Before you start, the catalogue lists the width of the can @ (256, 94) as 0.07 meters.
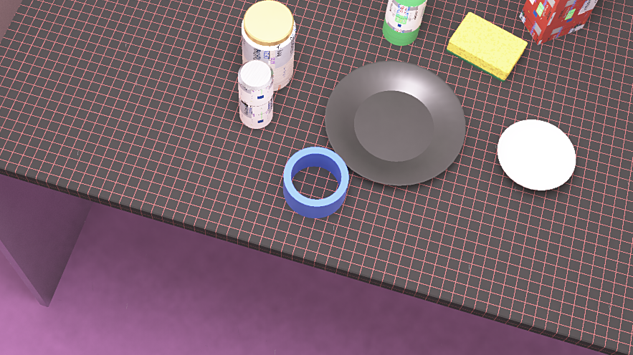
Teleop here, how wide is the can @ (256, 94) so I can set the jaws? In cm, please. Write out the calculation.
Real span = 7.0 cm (as stated)
No estimate is needed, so the answer is 7.0 cm.
